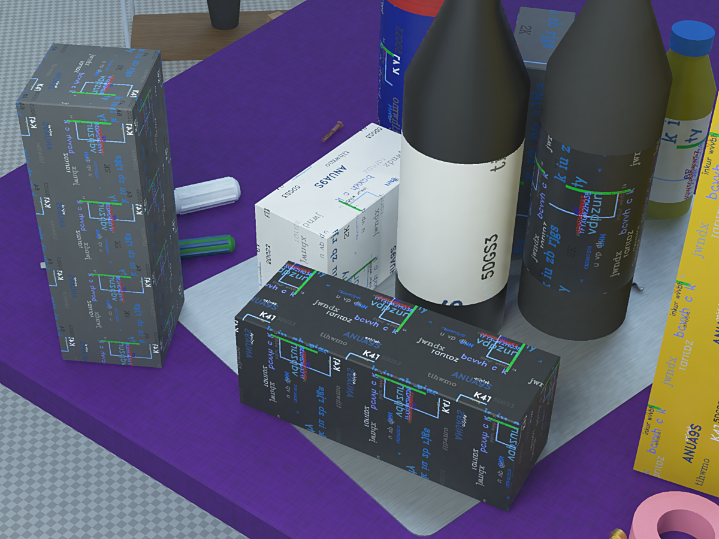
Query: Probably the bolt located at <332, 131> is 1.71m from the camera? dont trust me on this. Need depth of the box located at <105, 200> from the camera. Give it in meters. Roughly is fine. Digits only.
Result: 0.73
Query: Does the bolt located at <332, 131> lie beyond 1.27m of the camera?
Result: No.
